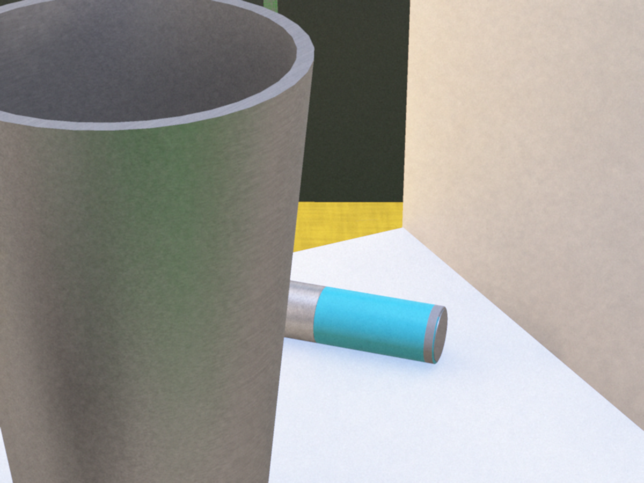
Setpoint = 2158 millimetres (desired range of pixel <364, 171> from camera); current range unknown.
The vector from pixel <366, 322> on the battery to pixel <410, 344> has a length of 12 millimetres.
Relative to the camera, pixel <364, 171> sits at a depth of 1734 millimetres.
